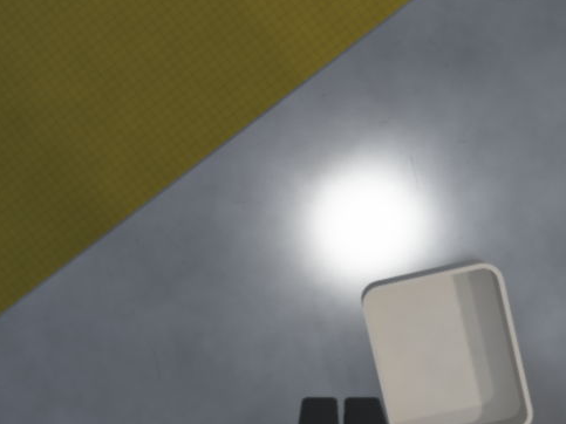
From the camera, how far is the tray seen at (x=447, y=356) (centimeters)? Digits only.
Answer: 40.9
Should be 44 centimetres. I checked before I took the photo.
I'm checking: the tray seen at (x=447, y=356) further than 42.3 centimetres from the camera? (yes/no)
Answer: yes
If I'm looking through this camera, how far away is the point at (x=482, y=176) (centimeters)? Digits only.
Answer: 43.3
